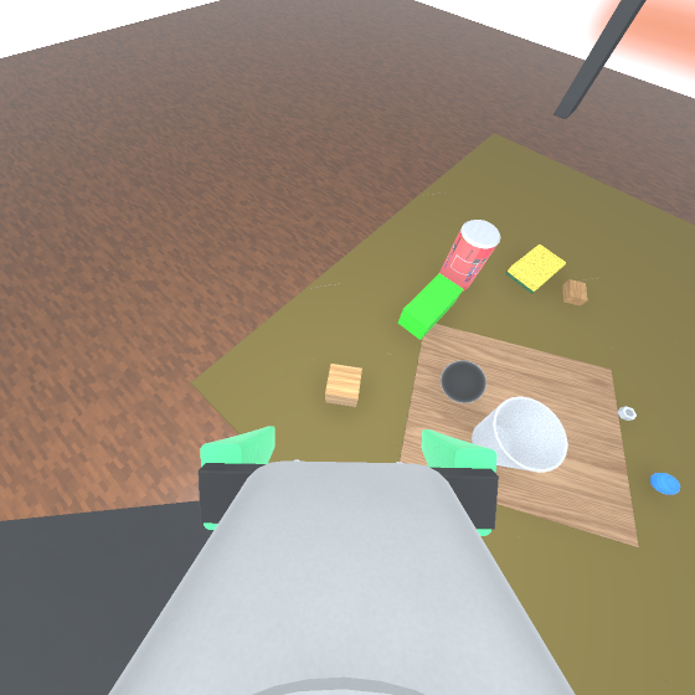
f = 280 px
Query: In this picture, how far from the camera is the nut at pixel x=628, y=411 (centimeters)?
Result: 46.6 centimeters
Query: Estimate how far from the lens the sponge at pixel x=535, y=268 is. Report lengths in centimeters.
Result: 57 centimeters
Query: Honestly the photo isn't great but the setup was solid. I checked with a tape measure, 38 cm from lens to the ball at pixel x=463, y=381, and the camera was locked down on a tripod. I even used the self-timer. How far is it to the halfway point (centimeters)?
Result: 19 centimeters
